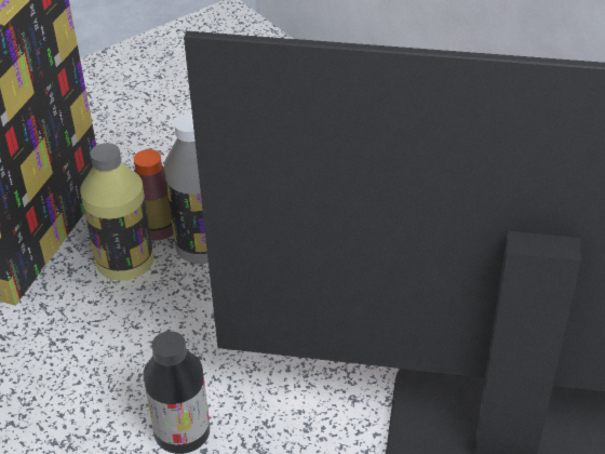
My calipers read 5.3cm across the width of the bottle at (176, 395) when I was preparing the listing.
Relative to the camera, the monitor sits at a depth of 88.5cm.
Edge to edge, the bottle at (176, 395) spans 5.3cm.
